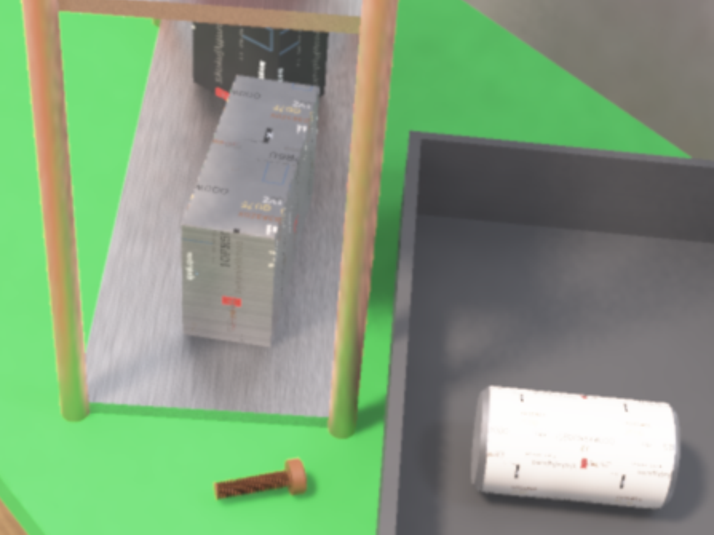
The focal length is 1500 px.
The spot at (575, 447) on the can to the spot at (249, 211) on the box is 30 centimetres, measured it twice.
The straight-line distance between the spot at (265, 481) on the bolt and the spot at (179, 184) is 35 centimetres.
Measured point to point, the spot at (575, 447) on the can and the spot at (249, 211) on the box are 30 centimetres apart.
